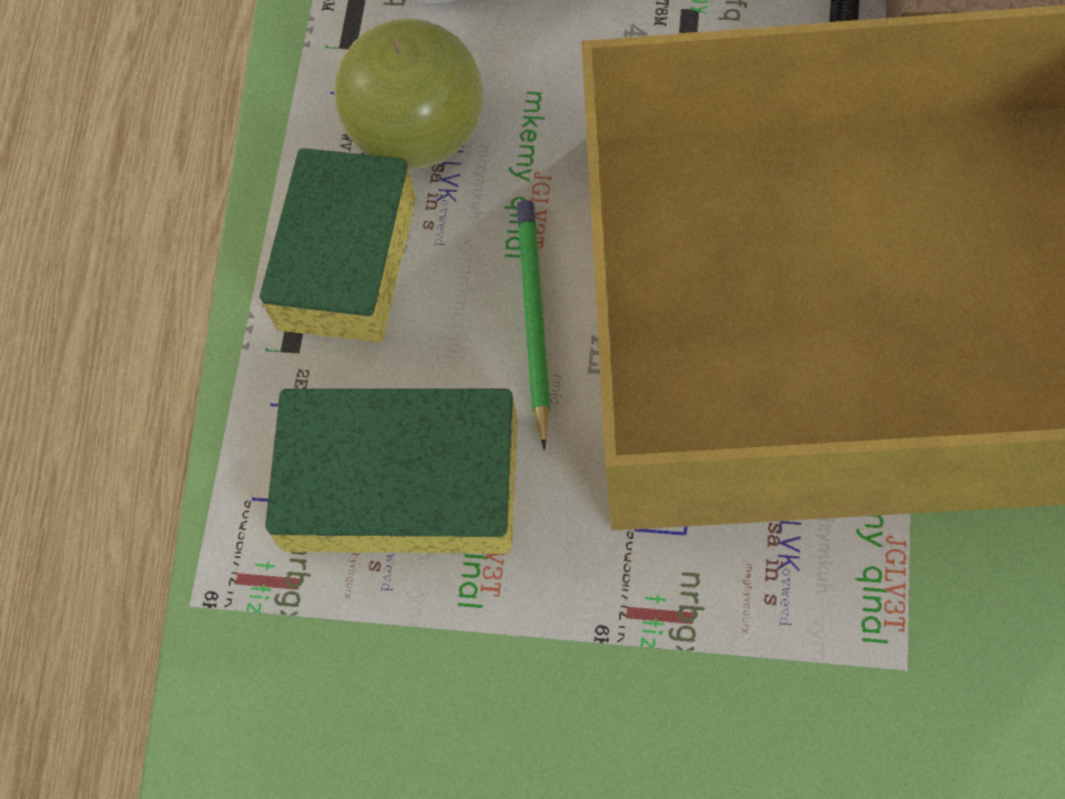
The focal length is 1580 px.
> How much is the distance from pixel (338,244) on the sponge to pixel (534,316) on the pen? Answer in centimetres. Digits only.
10.5
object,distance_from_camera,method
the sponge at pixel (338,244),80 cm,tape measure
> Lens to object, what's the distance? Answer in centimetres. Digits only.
80
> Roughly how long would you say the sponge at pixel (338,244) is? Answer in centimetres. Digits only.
9.6
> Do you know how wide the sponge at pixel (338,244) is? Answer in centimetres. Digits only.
6.5
